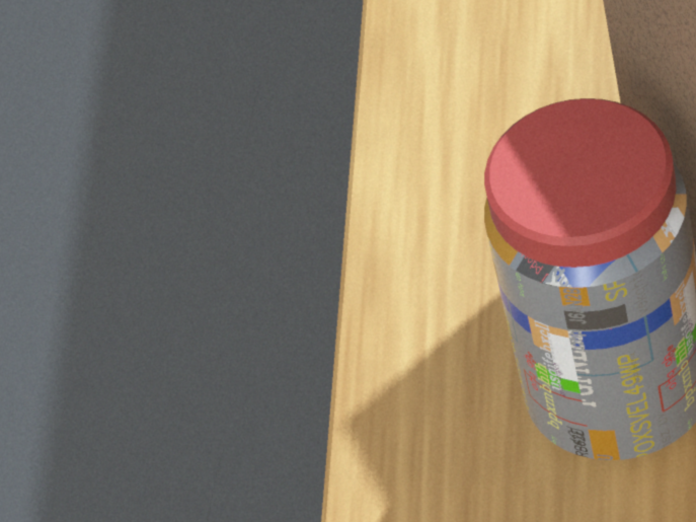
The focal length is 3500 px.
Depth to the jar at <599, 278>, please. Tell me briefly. It's 1104 millimeters away.
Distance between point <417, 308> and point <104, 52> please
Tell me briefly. It comes to 1184 millimeters.
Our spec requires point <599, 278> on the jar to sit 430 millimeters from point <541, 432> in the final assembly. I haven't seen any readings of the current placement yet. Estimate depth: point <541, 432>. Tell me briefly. About 1192 millimeters from the camera.
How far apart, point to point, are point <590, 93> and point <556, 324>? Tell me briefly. Estimated: 185 millimeters.
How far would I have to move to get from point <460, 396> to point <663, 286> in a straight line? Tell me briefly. roughly 121 millimeters
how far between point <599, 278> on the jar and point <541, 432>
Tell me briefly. roughly 103 millimeters
